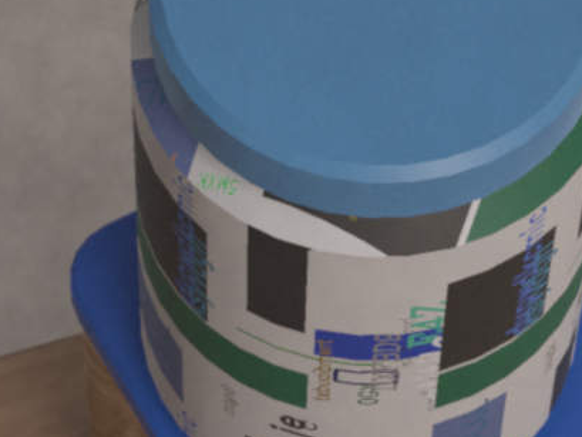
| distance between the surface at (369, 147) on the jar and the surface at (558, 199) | 0.039 m. |
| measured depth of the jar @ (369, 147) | 0.602 m. |
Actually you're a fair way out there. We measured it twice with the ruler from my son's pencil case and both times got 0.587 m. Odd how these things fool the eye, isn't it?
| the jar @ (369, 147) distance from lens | 0.587 m. |
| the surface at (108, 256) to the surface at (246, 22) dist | 0.123 m. |
